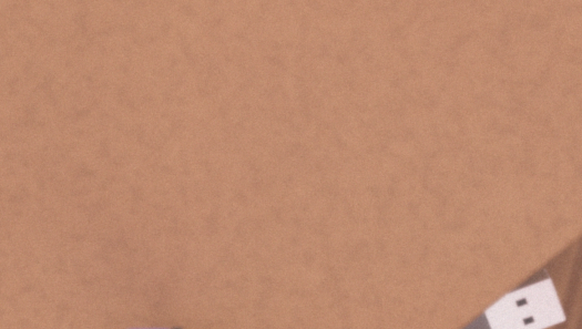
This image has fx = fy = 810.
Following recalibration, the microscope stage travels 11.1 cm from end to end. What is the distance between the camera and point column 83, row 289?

It's about 10.1 cm away.

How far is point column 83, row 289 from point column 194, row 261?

I'd say 1.4 cm.

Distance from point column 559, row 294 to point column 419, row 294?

Just about 5 cm.

